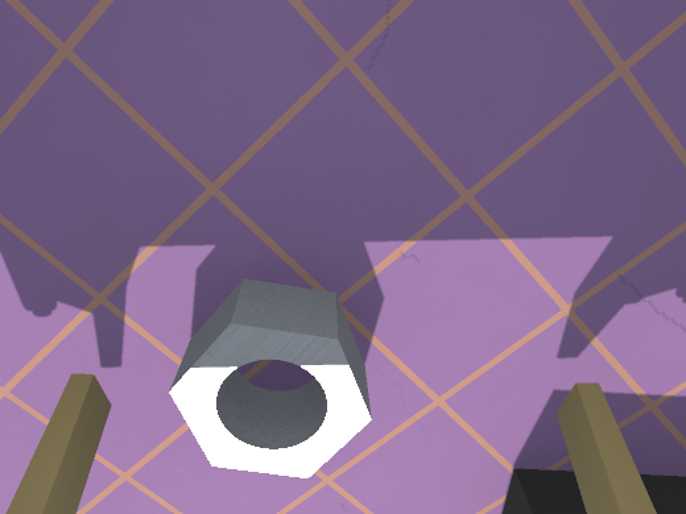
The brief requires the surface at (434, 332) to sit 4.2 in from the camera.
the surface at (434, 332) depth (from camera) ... 5.4 in
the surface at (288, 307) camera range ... 4.7 in
